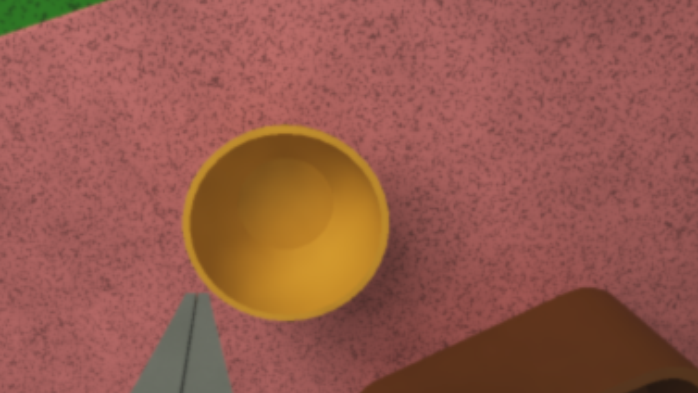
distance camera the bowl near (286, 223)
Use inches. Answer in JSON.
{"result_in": 10.9}

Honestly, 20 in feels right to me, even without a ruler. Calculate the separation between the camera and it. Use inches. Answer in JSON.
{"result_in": 10.9}

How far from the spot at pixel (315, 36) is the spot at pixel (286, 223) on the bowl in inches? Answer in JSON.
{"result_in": 3.3}

